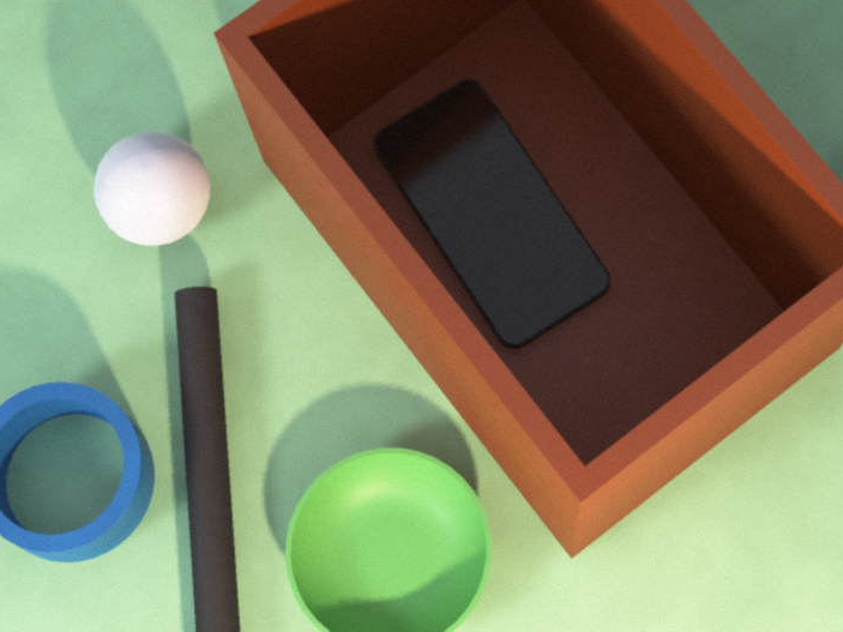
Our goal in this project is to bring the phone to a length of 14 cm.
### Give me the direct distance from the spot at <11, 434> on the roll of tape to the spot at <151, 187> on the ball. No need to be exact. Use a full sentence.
The segment joining the spot at <11, 434> on the roll of tape and the spot at <151, 187> on the ball has a length of 16 cm.

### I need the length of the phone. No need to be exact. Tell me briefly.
Along its longest axis, the phone measures 16 cm.

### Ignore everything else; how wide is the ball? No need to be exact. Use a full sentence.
The physical width of the ball comes out to 6 cm.

